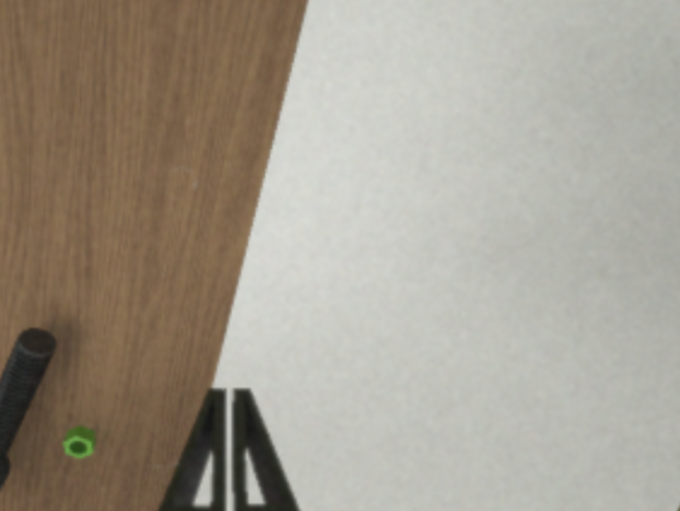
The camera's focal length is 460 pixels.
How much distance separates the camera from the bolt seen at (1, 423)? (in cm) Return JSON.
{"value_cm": 21}
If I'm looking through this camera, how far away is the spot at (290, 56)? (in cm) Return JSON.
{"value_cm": 19}
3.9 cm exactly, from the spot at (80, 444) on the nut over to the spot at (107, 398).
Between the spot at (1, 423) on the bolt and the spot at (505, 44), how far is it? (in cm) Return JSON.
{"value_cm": 29.9}
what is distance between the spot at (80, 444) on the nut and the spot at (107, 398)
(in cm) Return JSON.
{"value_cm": 3.9}
